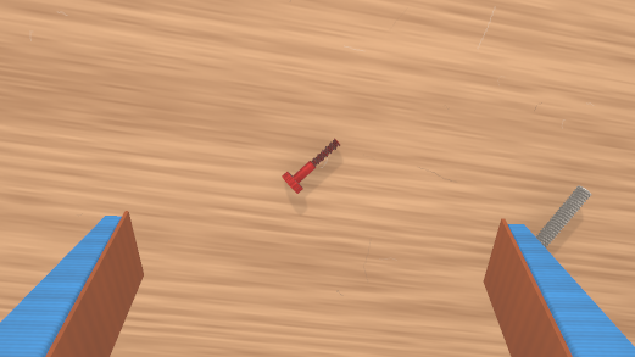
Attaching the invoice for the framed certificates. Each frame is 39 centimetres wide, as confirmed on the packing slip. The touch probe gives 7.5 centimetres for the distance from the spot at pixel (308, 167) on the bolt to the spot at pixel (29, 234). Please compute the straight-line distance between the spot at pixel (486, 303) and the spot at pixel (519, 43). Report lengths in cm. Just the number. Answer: 7.5
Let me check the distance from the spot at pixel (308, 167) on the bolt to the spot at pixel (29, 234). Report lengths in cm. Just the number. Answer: 7.5
